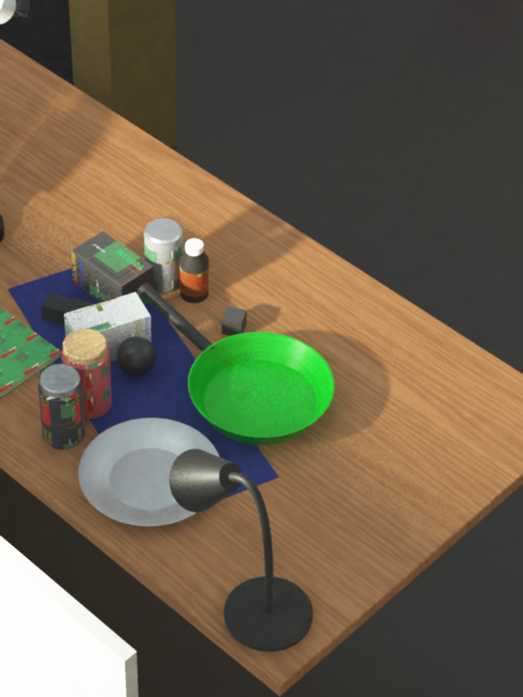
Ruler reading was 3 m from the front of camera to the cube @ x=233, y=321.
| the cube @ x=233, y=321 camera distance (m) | 3 |
